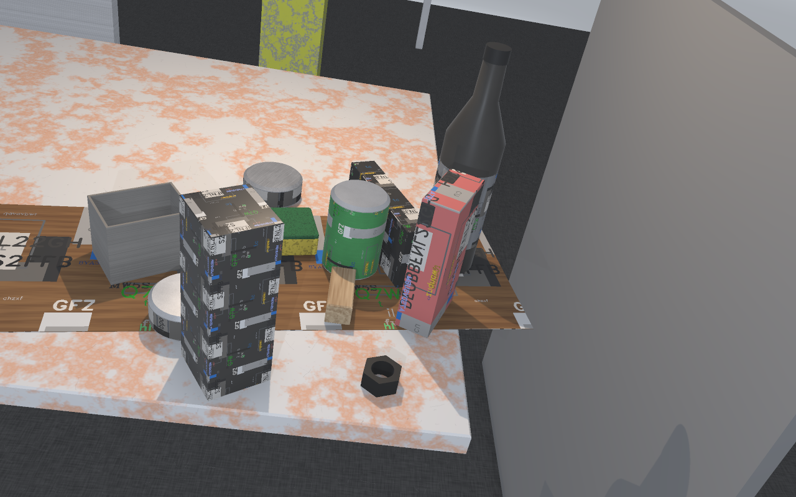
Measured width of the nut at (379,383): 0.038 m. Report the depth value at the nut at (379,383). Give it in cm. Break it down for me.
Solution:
True span ≈ 3.8 cm (as stated)
Edge pixels: (363, 372), (398, 380)
Span in pixels = √((398 - 363)² + (380 - 372)²) = 36 px
Focal length ≈ 680 px
Distance from the camera = focal length · true span / span in pixels = 680 · 3.8 / 36 = 71.8 cm
